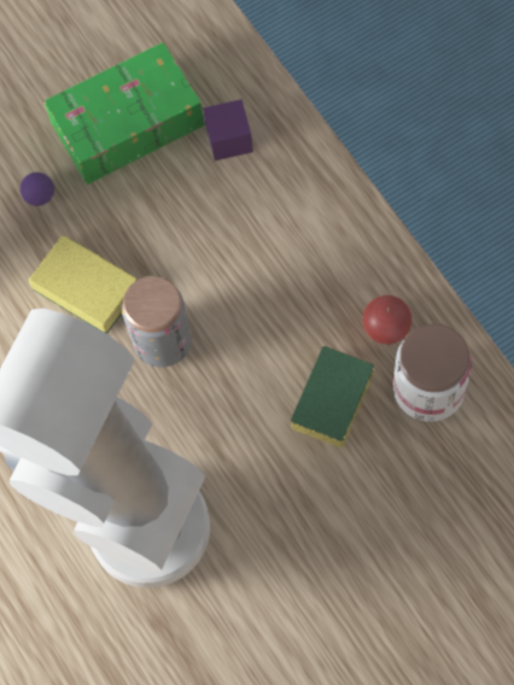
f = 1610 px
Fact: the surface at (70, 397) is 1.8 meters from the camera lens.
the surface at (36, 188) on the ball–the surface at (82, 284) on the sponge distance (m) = 0.2
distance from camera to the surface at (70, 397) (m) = 1.8
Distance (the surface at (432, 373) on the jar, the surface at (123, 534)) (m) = 0.5
